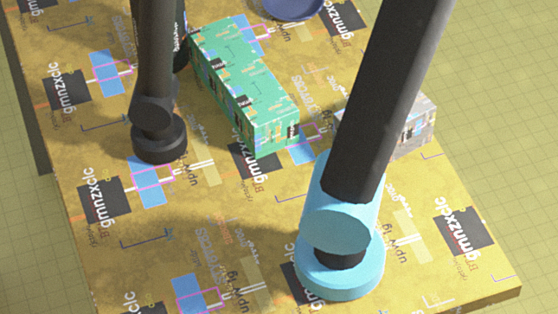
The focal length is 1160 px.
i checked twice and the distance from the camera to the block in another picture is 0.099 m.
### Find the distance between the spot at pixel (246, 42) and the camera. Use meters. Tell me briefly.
Along the camera's viewing axis, the spot at pixel (246, 42) is 1.62 m out.

